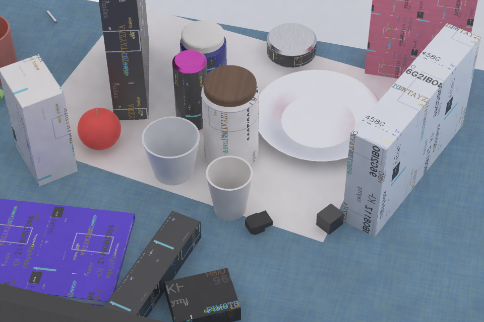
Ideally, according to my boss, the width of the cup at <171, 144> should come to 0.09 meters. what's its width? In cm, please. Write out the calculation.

Depth ≈ 160.8 cm
Endpoints: (148, 159), (199, 140)
Size in pixels = sqrt((199 - 148)^2 + (159 - 140)^2) = 54 px
Focal length ≈ 1070 px
True size = depth * size in pixels / focal length = 160.8 * 54 / 1070 = 8.1 cm
